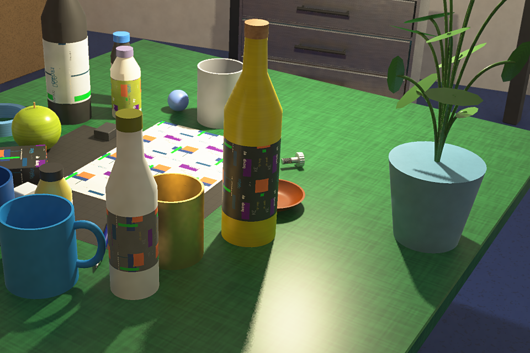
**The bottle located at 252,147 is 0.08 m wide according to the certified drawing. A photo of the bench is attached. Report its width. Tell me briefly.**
0.08 m

